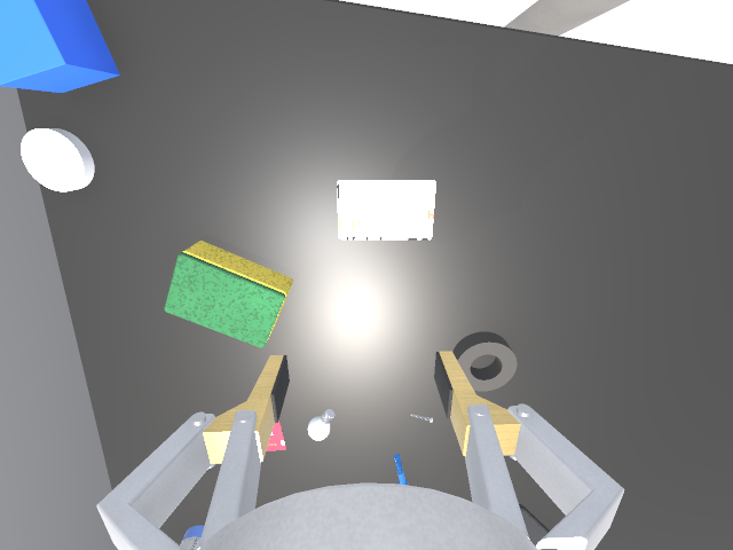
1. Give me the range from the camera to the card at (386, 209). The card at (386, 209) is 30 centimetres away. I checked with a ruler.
30 centimetres
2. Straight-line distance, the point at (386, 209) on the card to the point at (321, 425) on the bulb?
around 24.6 centimetres
